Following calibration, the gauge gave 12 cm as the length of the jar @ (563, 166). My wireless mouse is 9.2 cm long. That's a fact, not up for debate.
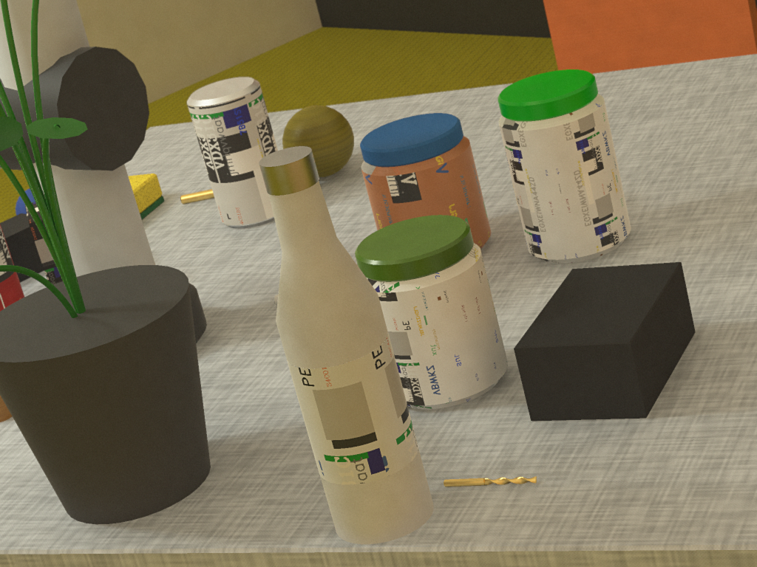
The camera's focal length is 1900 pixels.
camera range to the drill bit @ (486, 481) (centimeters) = 93.6
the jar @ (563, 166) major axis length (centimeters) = 12
